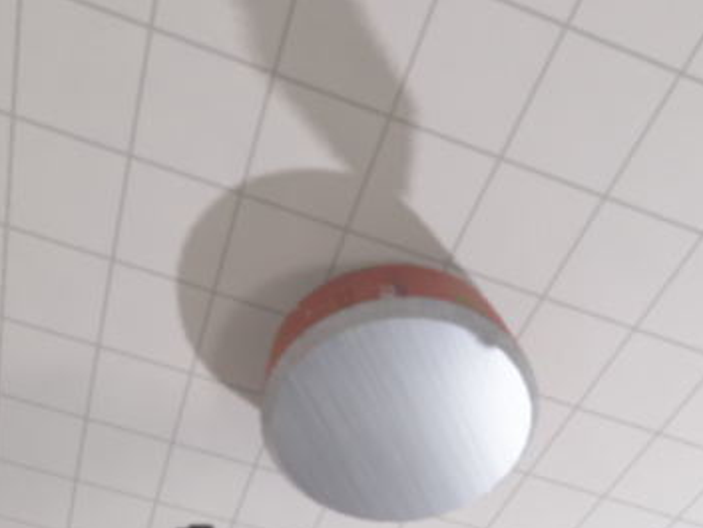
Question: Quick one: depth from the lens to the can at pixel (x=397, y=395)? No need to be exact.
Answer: The camera is 15 centimetres from the can at pixel (x=397, y=395).

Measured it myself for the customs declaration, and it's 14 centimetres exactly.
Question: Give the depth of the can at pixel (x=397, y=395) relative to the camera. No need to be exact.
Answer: 14 centimetres.

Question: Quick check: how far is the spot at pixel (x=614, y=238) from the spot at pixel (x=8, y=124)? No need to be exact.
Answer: Straight line: 17 centimetres.

